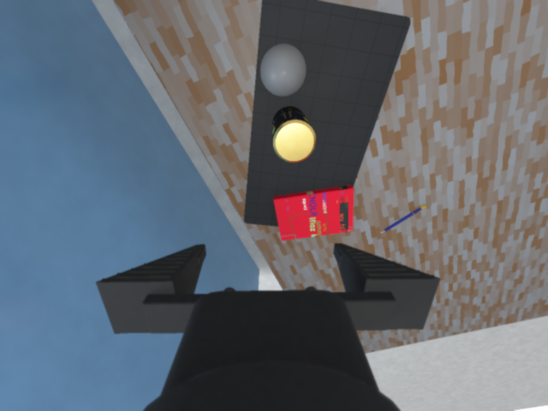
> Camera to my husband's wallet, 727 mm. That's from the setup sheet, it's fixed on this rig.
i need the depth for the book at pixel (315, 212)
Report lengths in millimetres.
approx. 558 mm
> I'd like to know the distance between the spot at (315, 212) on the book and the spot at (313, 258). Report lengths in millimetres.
approx. 165 mm
